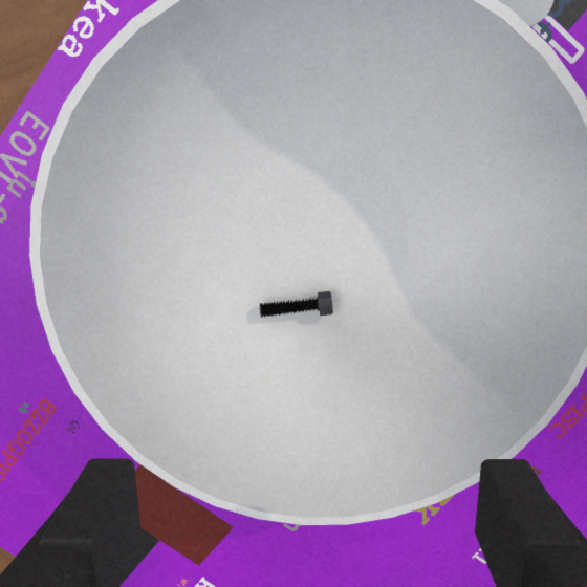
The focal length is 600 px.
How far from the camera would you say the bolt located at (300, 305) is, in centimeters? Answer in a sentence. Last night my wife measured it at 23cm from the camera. Measured from the camera, the bolt located at (300, 305) is 23cm away.
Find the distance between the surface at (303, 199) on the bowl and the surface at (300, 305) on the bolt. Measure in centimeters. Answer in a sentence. The segment joining the surface at (303, 199) on the bowl and the surface at (300, 305) on the bolt has a length of 4cm.
